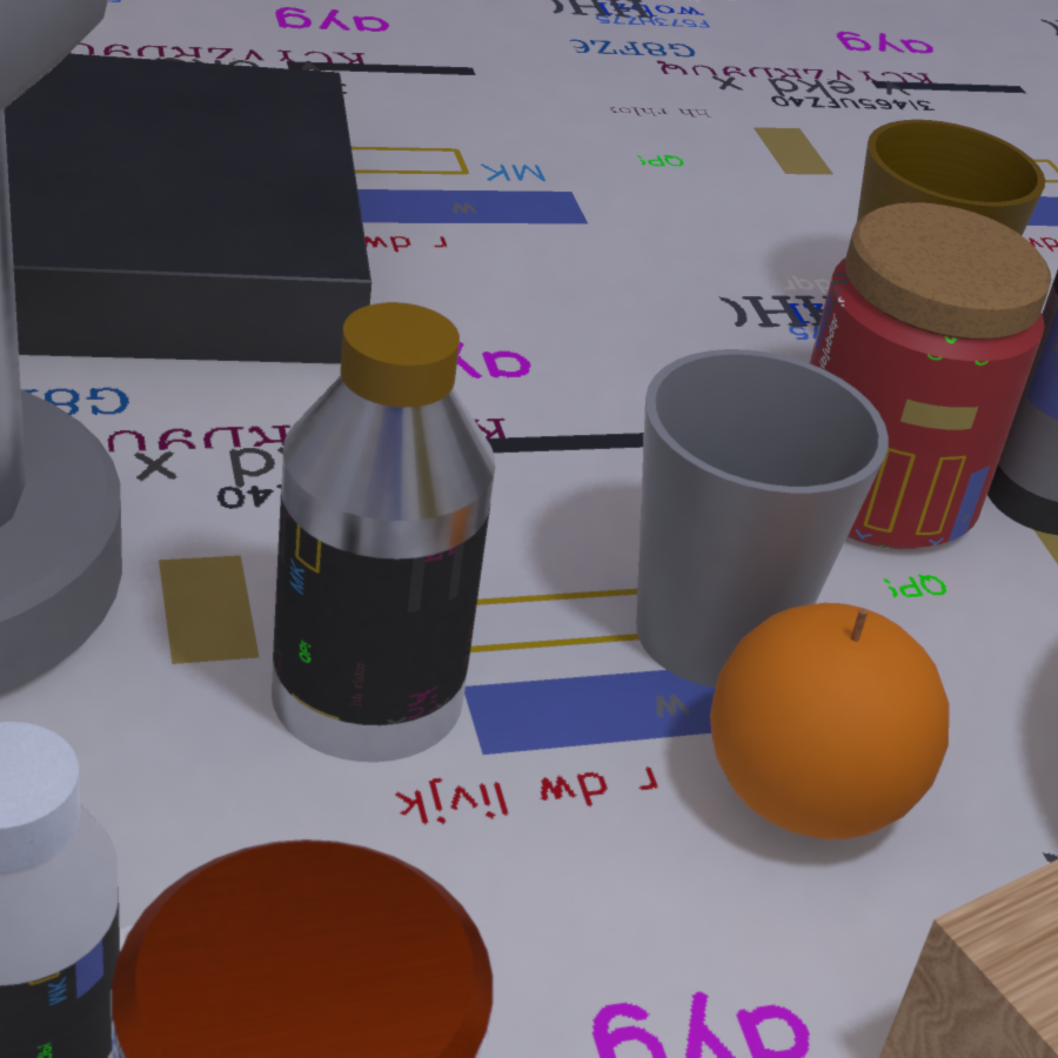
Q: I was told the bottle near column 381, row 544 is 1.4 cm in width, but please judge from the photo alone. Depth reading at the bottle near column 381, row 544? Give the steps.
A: Real size ≈ 5.6 cm
Edges: (278, 526), (485, 538)
Size in pixels = √((485 − 278)² + (538 − 526)²) = 207 px
Focal length ≈ 1800 px
Distance = focal length × real size ÷ size in pixels = 1800 × 5.6 ÷ 207 = 48.7 cm
